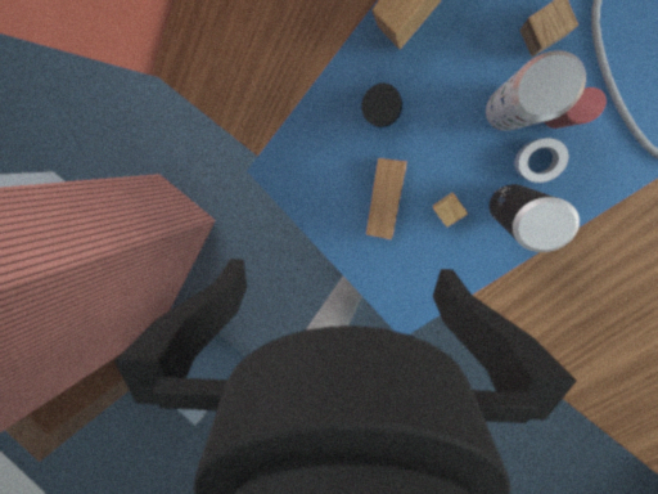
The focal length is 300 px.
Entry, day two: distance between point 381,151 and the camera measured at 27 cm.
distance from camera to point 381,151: 27 cm
